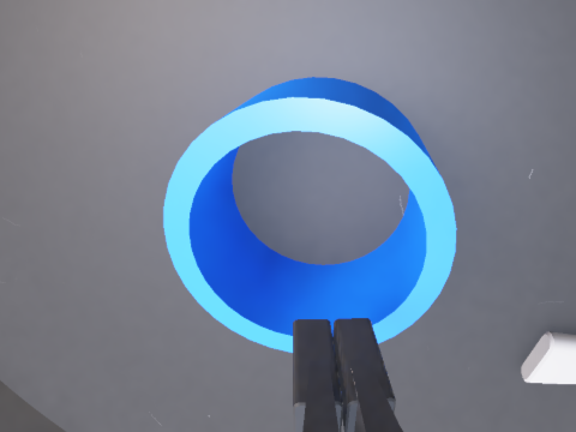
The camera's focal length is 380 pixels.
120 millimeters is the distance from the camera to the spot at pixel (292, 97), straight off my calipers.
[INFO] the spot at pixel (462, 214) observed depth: 190 millimeters
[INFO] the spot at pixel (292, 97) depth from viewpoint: 120 millimeters
